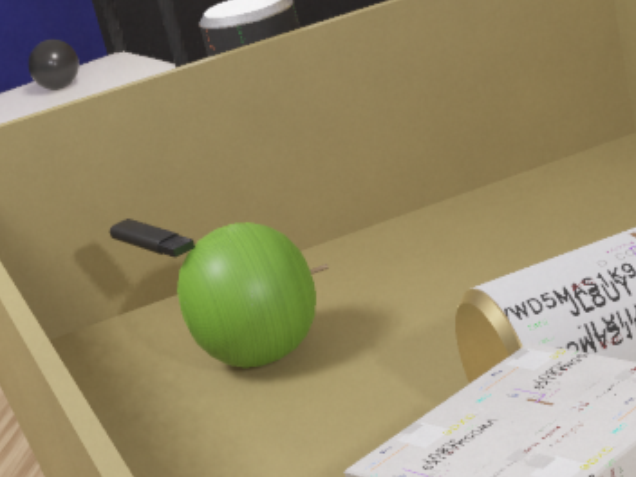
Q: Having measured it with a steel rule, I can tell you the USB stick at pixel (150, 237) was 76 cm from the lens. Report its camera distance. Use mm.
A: 760 mm
